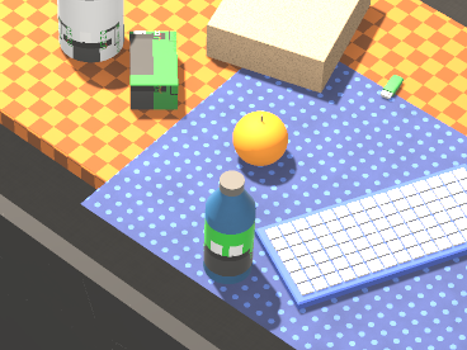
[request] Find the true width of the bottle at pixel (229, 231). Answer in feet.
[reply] 0.2 feet
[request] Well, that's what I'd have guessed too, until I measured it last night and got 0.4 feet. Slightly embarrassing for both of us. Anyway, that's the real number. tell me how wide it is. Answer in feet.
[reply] 0.4 feet
